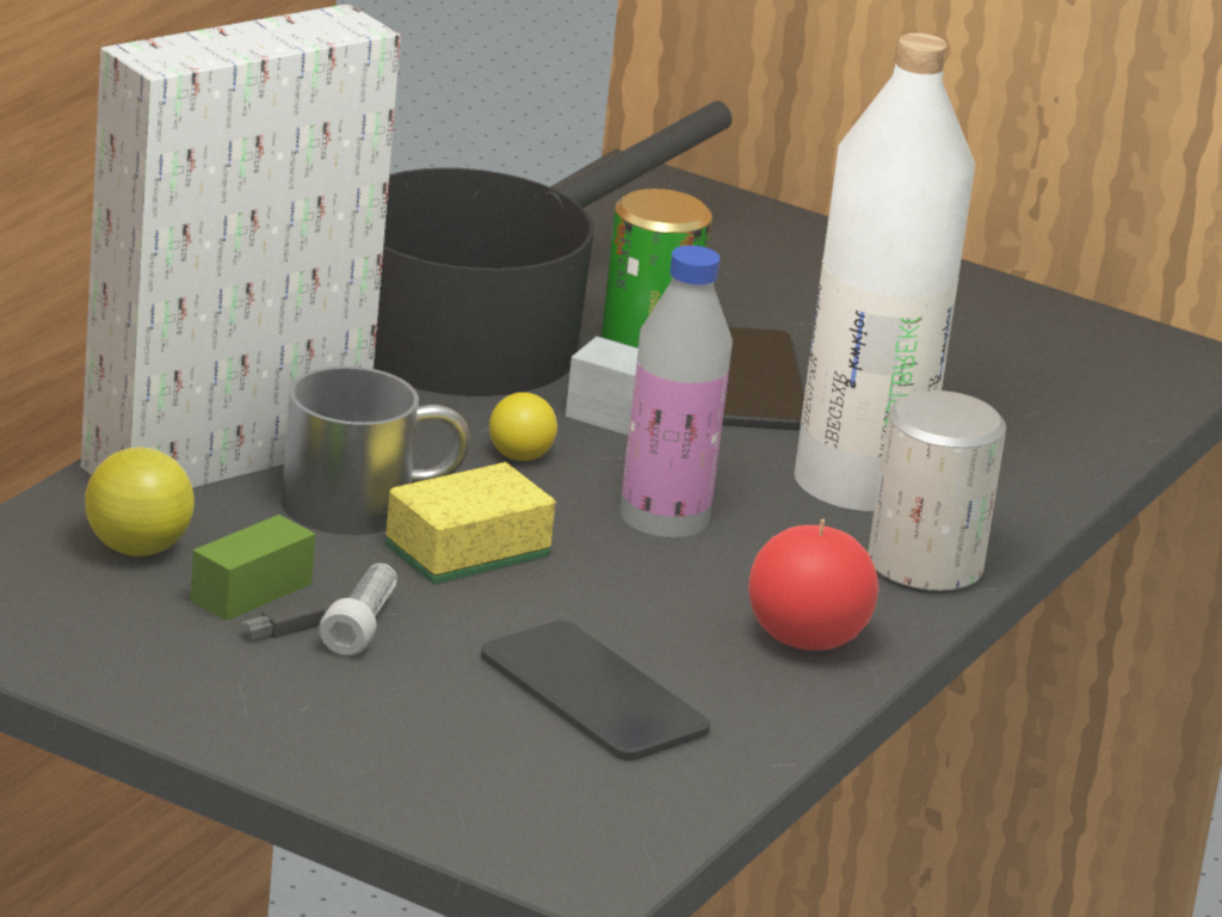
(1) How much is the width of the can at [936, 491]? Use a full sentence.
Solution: The can at [936, 491] has a width of 0.07 m.
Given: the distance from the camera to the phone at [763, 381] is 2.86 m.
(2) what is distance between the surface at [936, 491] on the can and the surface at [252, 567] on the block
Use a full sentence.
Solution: Measured in 3D, the distance from the surface at [936, 491] on the can to the surface at [252, 567] on the block is 0.43 m.
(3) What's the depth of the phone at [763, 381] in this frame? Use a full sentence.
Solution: The z-distance from the camera to the phone at [763, 381] is 2.86 m.
